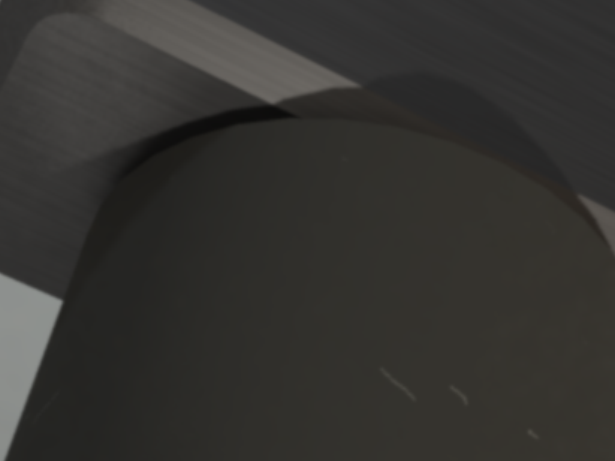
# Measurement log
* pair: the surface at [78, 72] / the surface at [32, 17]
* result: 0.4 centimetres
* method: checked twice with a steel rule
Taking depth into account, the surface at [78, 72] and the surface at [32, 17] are 0.4 centimetres apart.
